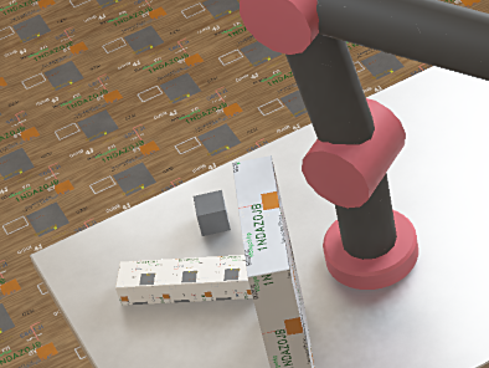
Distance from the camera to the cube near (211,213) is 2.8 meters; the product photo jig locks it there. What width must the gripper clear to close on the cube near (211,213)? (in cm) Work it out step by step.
Distance from the camera = 280.0 cm, as given
Edge pixels: (196, 216), (226, 209)
Span in the image = √((226 - 196)² + (216 - 209)²) = 31 px
Focal length ≈ 1830 px
Physical span = distance from the camera · span in the image / focal length = 280.0 · 31 / 1830 = 4.7 cm
